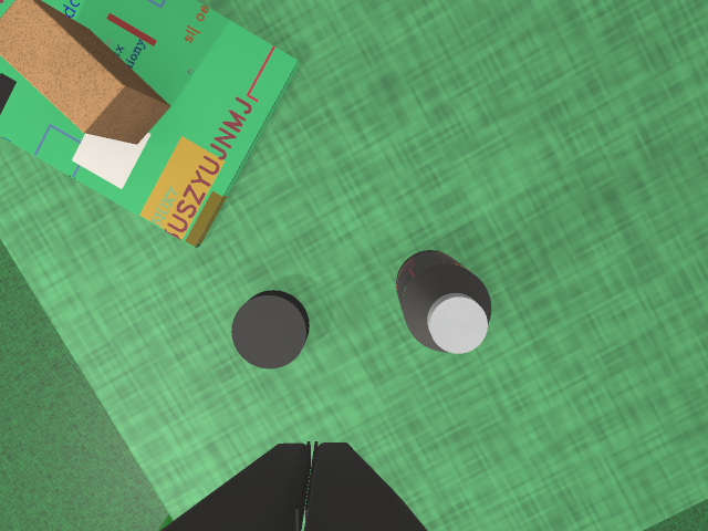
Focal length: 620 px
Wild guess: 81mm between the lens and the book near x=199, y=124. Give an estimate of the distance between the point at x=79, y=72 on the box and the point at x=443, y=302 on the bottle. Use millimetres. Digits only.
248
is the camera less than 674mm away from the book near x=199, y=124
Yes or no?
yes
